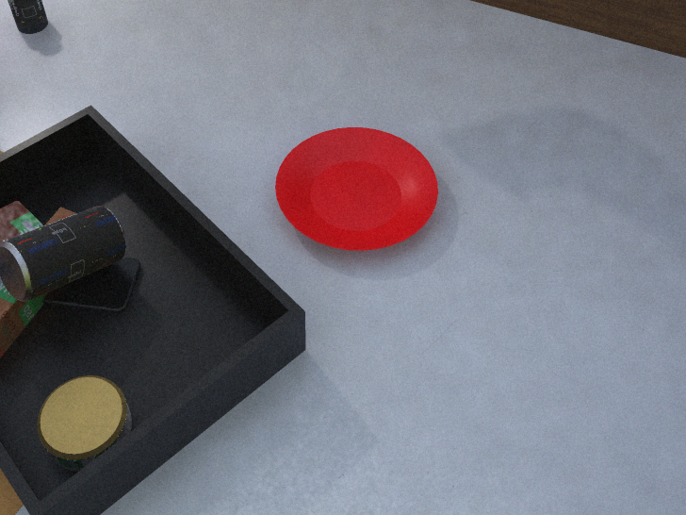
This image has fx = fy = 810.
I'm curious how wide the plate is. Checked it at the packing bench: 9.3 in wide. 9.3 in
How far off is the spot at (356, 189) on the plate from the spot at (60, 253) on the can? Approximately 17.3 in
